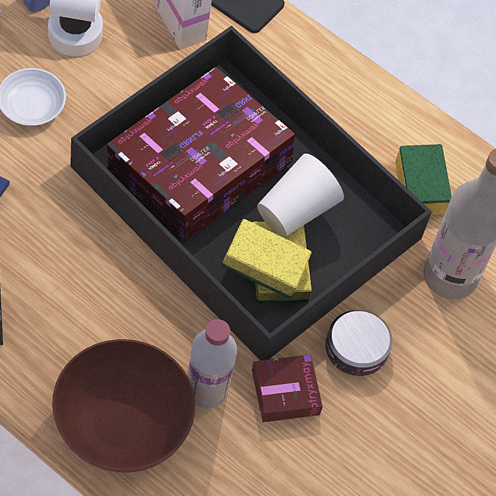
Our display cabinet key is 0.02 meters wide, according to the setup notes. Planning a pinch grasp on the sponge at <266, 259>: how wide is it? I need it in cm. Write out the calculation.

Depth ≈ 234.3 cm
Endpoints: (255, 282), (278, 235)
Size in the image = √((278 − 255)² + (282 − 235)²) = 52 px
Focal length ≈ 1760 px
Real size = depth × size in the image ÷ focal length = 234.3 × 52 ÷ 1760 = 6.9 cm
